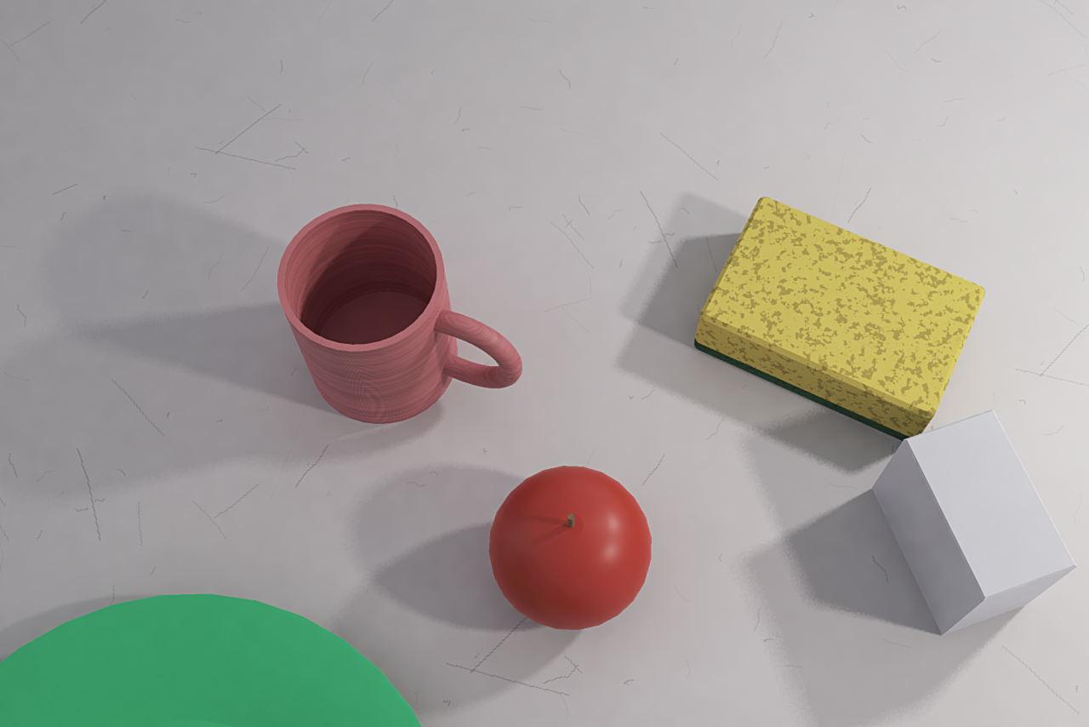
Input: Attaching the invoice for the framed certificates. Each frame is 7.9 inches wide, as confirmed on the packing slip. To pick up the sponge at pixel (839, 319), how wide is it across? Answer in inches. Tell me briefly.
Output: Around 3 inches, I'd say.
